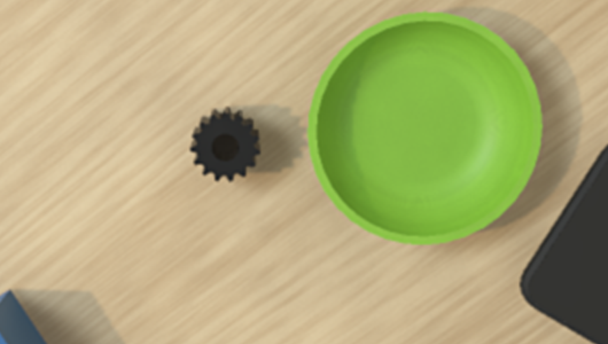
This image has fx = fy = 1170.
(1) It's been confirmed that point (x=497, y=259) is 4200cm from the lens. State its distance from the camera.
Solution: Roughly 44cm. The 4200cm figure must have the wrong number or unit.
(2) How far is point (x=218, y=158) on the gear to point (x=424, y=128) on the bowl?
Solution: about 7.6cm
